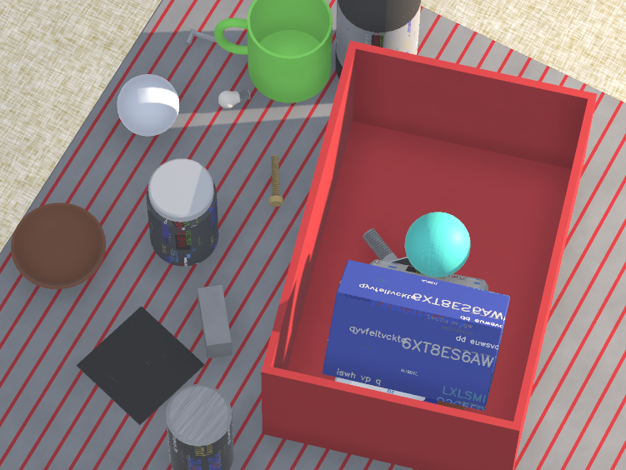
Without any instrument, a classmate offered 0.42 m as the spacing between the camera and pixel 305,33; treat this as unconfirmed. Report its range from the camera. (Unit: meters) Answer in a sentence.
The camera is separated from pixel 305,33 by 3.48 m.
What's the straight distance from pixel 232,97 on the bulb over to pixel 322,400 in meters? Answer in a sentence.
The 3D distance between pixel 232,97 on the bulb and pixel 322,400 comes to 0.42 m.
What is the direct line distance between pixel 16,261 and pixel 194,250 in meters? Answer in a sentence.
Measured point to point, pixel 16,261 and pixel 194,250 are 0.19 m apart.
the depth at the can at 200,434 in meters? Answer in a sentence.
The range from the camera to the can at 200,434 is 3.15 m.
